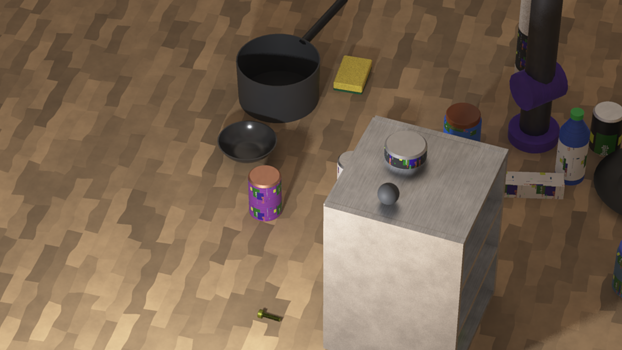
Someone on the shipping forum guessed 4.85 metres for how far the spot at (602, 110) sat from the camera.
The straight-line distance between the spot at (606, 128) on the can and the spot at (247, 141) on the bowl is 0.83 metres.
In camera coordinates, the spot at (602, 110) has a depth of 4.17 metres.
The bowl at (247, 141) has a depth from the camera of 4.25 metres.
